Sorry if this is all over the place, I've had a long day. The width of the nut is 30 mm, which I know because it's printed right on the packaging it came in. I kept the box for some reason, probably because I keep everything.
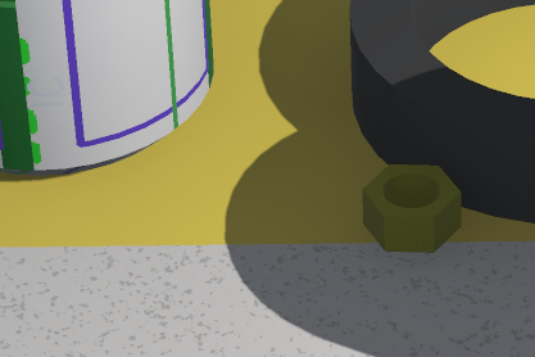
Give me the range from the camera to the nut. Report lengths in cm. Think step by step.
True size = 3.0 cm (given)
Endpoints: (363, 208), (459, 208)
Size in pixels = 459 - 363 = 96 px
Focal length ≈ 2920 px
Distance from the camera = focal length * true size / size in pixels = 2920 * 3.0 / 96 = 91.2 cm
